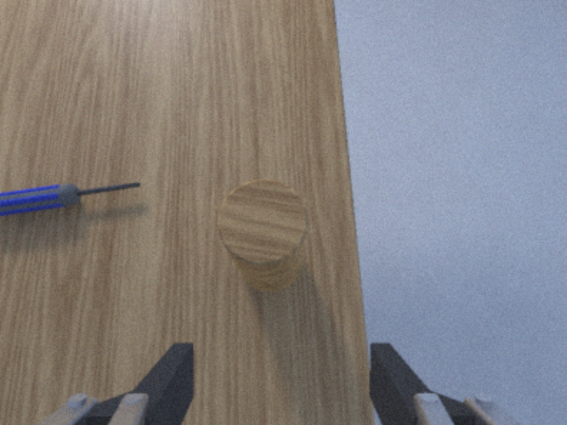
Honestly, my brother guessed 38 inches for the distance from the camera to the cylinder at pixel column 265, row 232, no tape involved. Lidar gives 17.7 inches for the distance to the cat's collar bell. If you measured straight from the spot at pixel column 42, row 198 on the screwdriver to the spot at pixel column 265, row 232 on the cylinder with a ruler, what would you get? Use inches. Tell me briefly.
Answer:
Roughly 7 inches.
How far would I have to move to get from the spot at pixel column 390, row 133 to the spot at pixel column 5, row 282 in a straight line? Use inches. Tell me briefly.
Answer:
Straight line: 46.6 inches.
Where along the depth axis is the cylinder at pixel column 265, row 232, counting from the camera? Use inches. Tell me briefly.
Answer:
Estimated at 7.1 inches.
